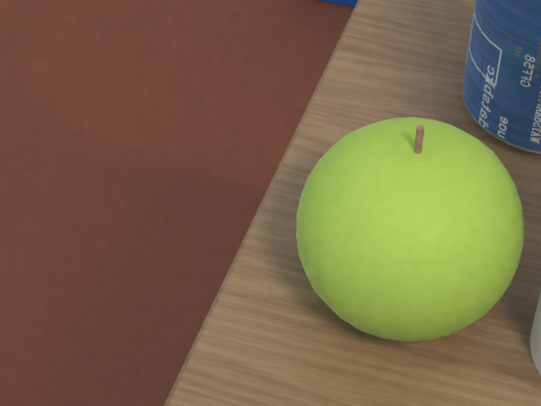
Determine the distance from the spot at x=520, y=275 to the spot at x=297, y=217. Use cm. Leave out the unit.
9.3

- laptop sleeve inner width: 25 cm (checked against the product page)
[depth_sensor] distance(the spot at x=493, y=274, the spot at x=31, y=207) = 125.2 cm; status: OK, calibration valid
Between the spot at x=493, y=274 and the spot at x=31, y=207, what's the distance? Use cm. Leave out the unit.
125.2

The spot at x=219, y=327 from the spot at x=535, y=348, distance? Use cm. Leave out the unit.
10.9

